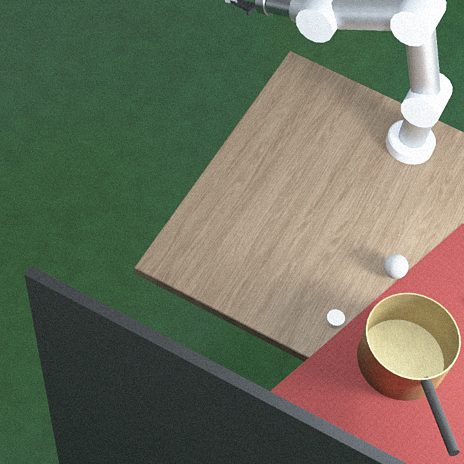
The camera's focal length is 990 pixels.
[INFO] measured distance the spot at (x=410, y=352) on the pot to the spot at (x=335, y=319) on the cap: 18 cm
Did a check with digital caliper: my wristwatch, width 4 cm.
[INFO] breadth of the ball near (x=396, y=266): 5 cm
